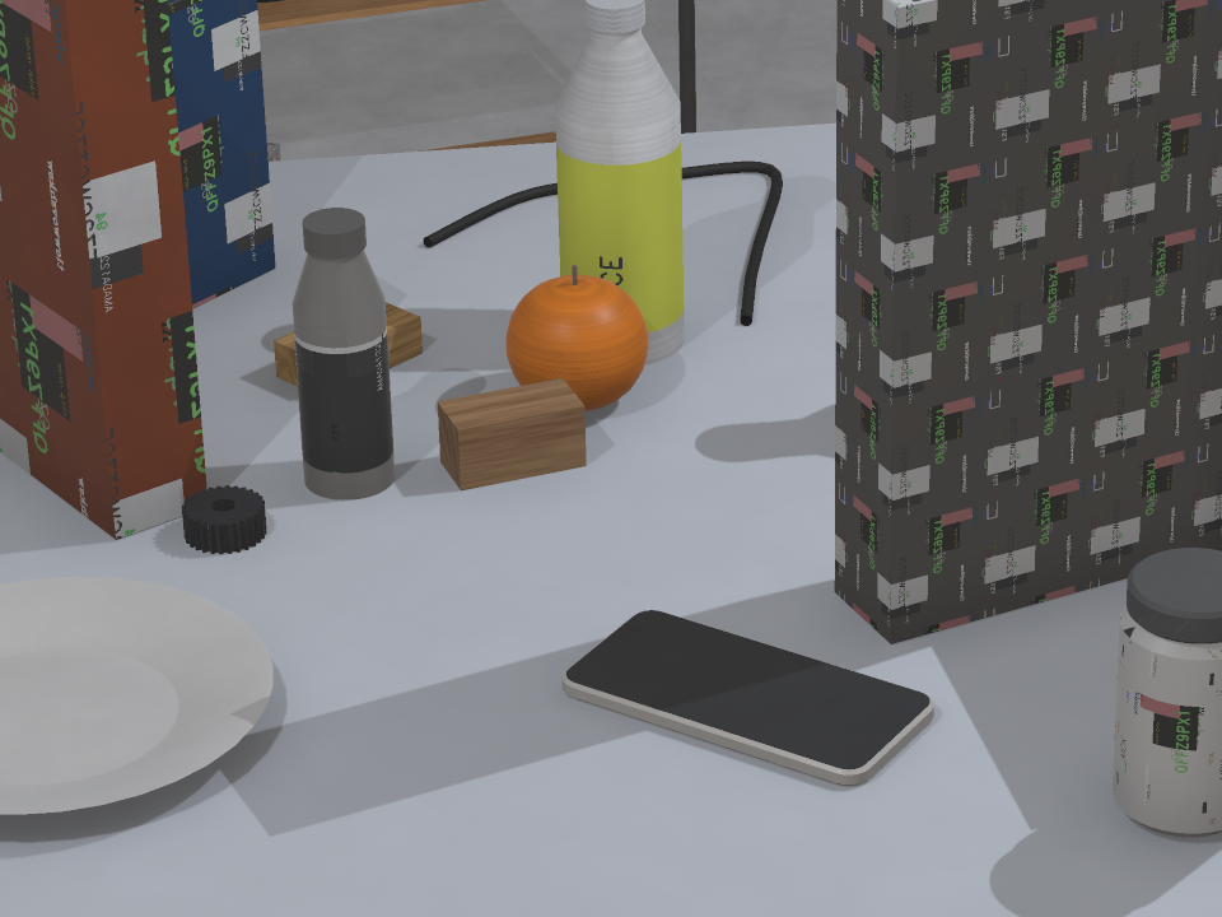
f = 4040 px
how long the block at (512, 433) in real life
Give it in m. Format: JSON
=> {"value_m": 0.07}
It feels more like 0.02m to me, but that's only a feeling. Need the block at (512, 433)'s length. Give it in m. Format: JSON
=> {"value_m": 0.07}
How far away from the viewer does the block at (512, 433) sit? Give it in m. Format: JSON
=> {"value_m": 1.97}
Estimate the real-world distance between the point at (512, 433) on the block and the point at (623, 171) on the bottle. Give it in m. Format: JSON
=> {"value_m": 0.16}
